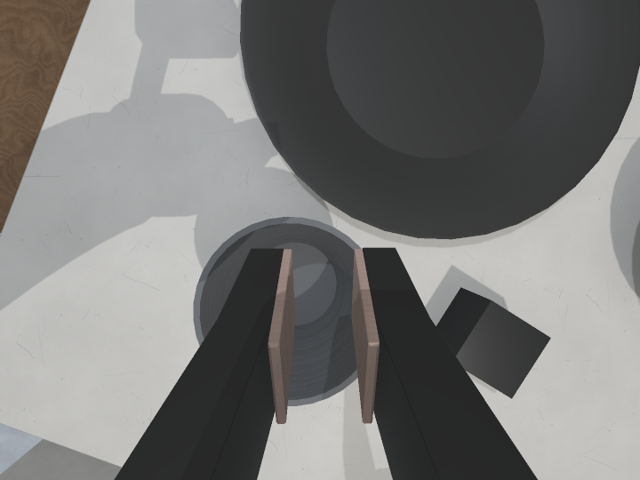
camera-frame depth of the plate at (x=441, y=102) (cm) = 25.2
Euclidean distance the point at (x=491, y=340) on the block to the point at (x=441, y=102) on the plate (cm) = 15.6
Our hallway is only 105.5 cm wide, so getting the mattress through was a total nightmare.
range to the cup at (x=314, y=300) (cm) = 25.5
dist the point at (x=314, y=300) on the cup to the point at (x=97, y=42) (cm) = 22.2
